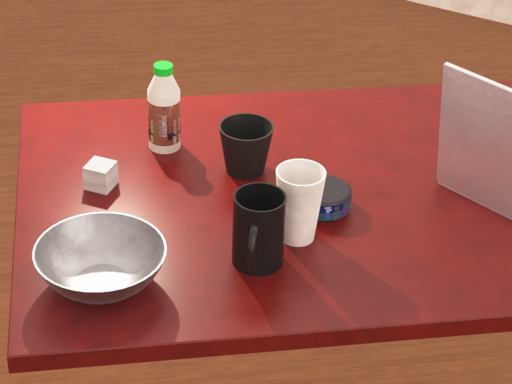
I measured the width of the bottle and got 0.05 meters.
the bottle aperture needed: 0.05 meters
